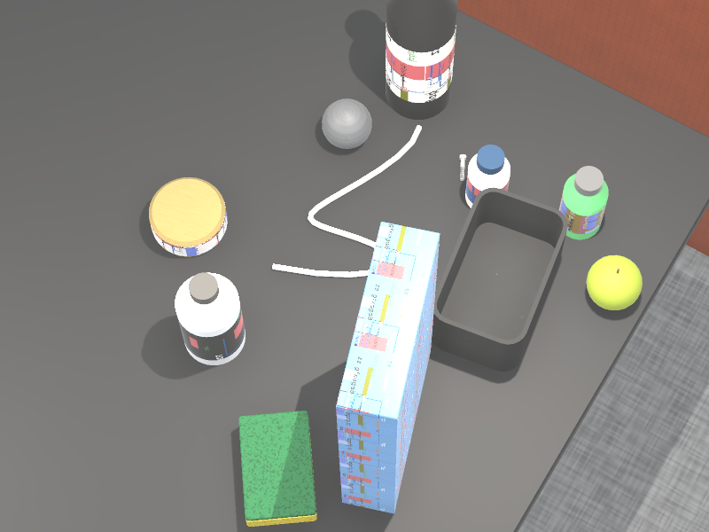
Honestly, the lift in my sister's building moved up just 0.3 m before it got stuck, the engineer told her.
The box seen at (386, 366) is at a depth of 1.6 m.
